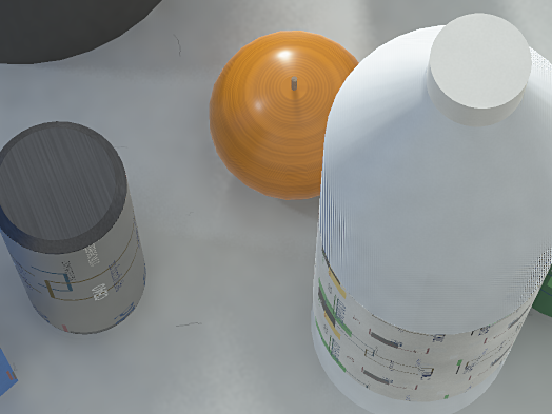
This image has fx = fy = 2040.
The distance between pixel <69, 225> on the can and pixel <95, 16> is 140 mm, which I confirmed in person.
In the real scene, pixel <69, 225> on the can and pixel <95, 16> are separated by 140 mm, point to point.
